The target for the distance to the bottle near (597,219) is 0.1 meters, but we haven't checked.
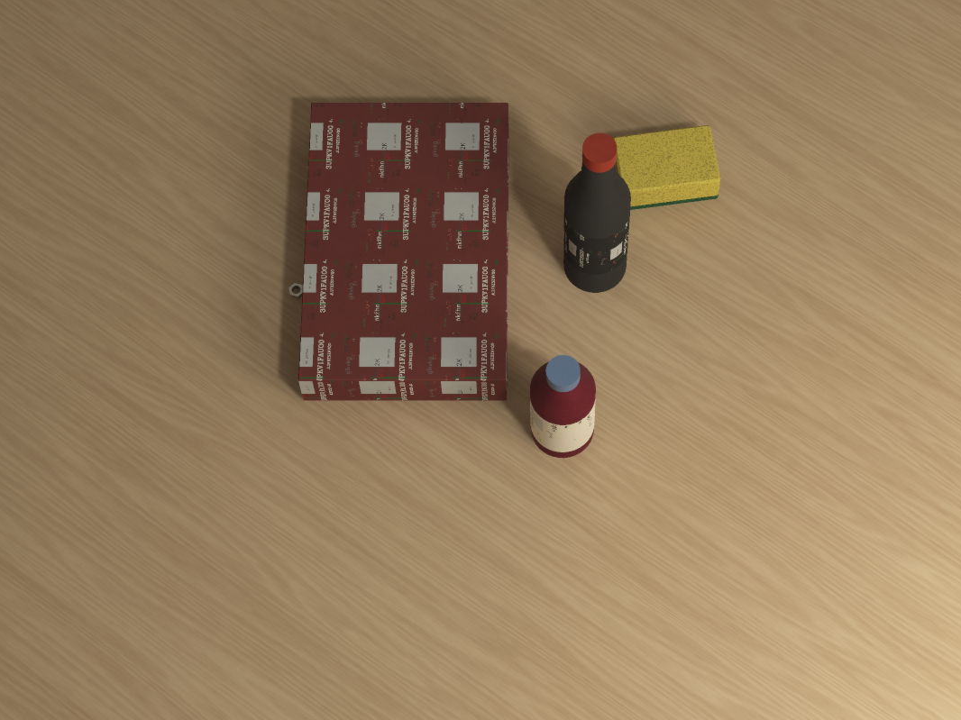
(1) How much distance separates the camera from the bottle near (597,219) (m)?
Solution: 2.09 meters
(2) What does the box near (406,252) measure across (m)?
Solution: 0.19 meters
